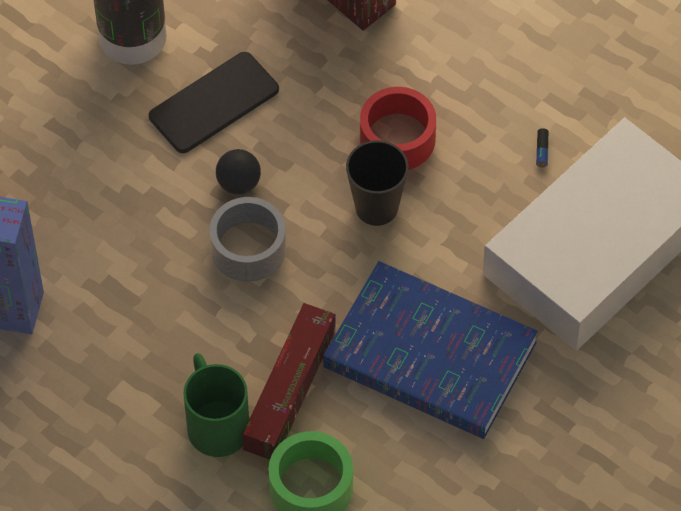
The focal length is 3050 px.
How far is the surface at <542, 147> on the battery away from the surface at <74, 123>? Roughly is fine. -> About 2 ft
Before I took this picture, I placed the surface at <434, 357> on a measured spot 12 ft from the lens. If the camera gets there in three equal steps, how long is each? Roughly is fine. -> 4 ft
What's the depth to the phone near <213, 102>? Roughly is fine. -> About 13 ft
